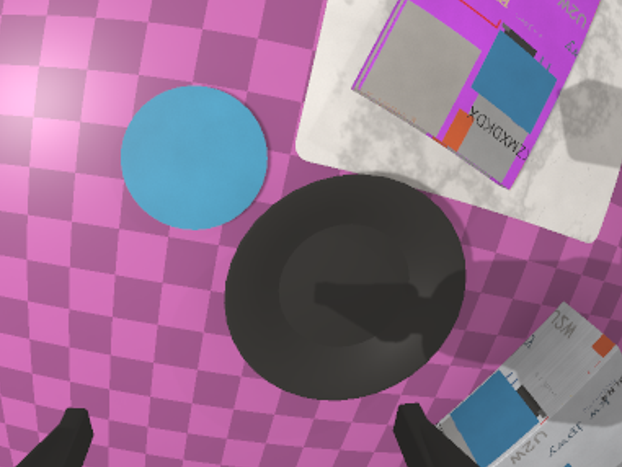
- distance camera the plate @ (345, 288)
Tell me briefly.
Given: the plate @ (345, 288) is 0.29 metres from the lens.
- The camera sees the plate @ (345, 288) at a depth of 0.29 metres.
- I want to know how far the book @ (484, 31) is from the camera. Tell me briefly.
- In camera coordinates, the book @ (484, 31) has a depth of 0.24 metres.
